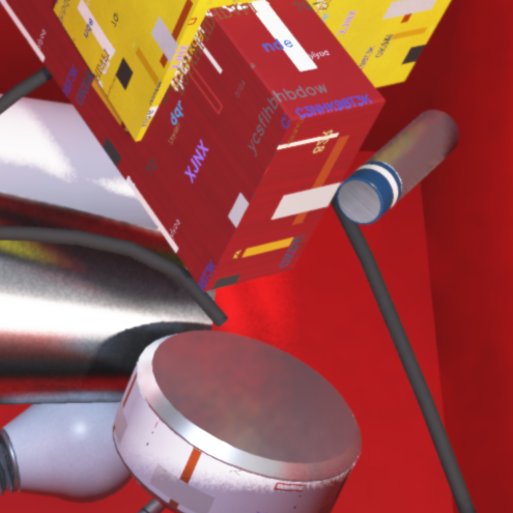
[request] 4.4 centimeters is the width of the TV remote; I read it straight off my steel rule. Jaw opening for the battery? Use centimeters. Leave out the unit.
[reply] 1.8
